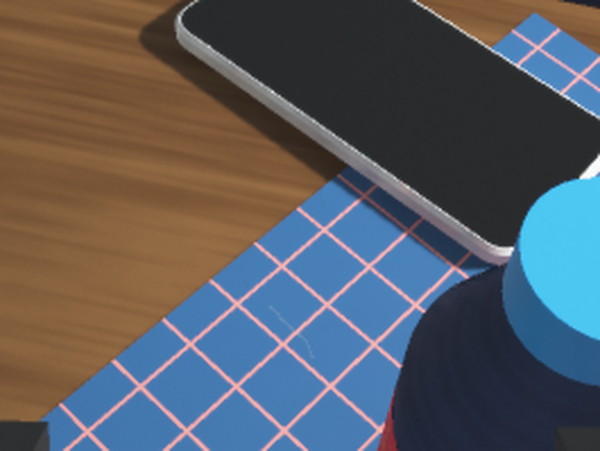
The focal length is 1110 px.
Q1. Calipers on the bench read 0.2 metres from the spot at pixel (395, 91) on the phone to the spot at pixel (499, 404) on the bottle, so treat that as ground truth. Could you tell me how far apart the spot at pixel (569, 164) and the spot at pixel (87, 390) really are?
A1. 0.165 metres.

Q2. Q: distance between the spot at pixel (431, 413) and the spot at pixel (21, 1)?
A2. 0.258 metres.

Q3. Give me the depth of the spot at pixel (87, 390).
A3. 0.31 metres.

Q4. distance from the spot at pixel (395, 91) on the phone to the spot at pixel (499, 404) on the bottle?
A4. 0.2 metres.

